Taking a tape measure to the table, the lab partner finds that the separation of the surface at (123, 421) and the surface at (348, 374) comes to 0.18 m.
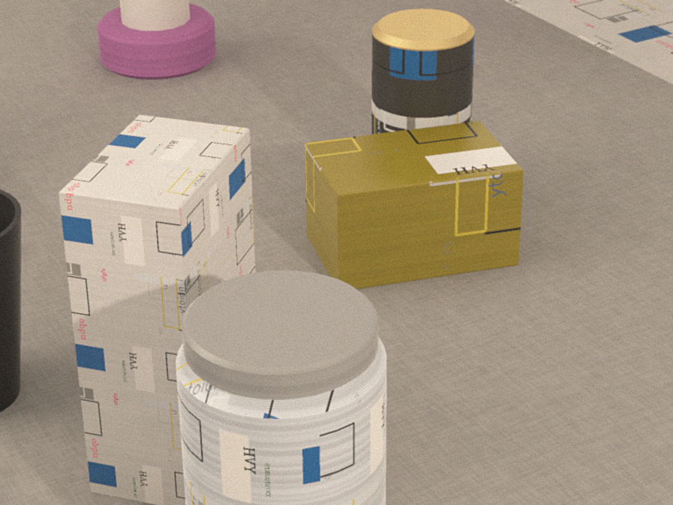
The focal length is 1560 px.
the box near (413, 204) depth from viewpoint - 0.945 m
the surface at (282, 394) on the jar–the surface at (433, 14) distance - 0.479 m
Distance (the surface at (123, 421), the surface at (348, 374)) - 0.18 m
